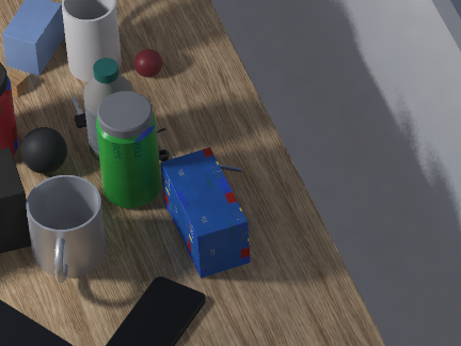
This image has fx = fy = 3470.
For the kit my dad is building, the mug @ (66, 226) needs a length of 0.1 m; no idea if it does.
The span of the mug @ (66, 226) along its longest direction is 0.12 m.
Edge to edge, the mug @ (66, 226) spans 0.09 m.
